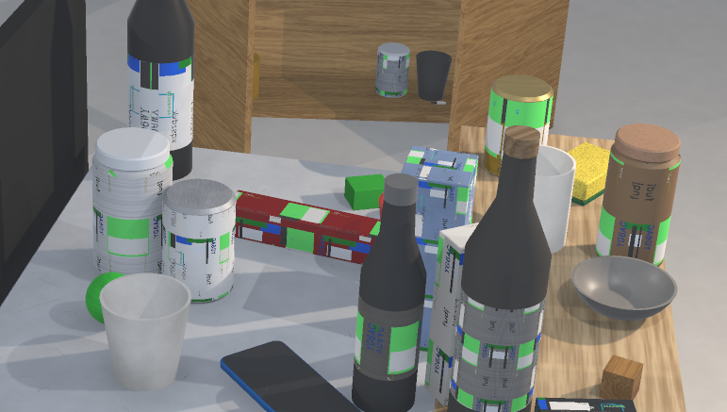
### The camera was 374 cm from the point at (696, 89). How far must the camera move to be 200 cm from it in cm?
That would be 174 cm.

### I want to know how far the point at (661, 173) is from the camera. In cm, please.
The depth is 163 cm.

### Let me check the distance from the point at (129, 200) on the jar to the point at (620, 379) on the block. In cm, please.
It comes to 50 cm.

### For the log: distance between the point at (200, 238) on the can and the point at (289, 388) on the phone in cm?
It comes to 19 cm.

